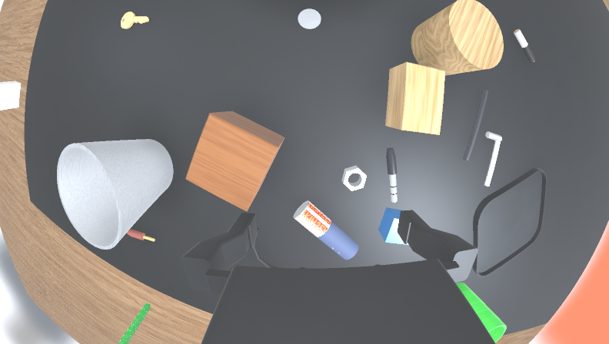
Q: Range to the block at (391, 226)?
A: 0.202 metres.
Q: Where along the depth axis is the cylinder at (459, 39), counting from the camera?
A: 0.118 metres.
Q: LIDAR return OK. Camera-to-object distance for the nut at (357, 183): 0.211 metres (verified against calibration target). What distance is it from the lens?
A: 0.211 metres.
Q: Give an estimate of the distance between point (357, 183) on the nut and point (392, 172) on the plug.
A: 0.035 metres.
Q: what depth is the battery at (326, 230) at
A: 0.208 metres.
